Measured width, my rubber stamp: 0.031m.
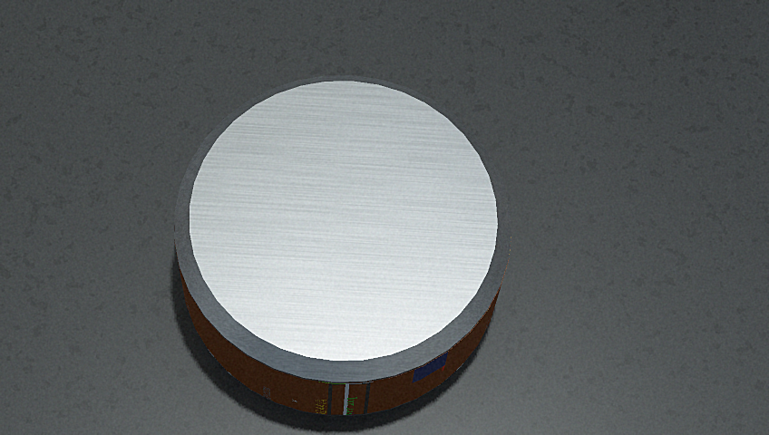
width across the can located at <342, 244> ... 0.08m
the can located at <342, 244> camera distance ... 0.39m
